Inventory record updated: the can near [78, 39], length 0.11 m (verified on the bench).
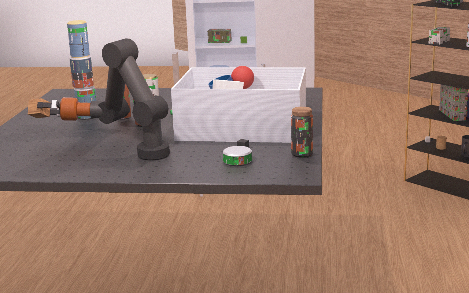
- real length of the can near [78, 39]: 0.11 m
